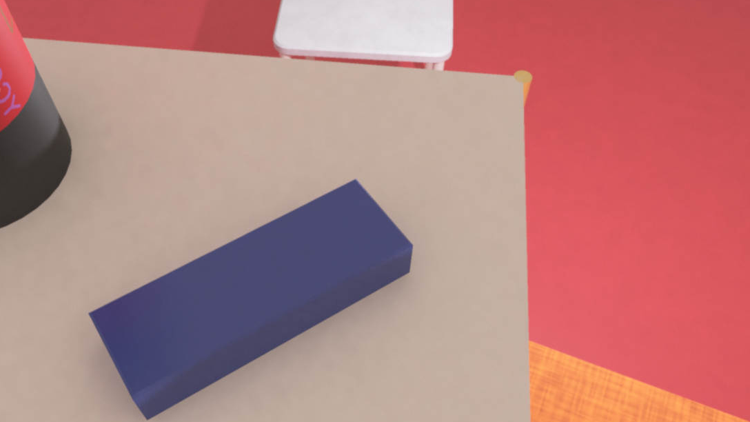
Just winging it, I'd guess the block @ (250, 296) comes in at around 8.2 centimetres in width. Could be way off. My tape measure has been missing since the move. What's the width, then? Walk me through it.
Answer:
Distance from the camera: about 23.8 cm
Endpoints: (231, 241), (283, 343)
Size in the image = sqrt((283 - 231)^2 + (343 - 241)^2) = 114 px
Focal length: about 680 px
True size = distance from the camera * size in the image / focal length = 23.8 * 114 / 680 = 4.0 cm
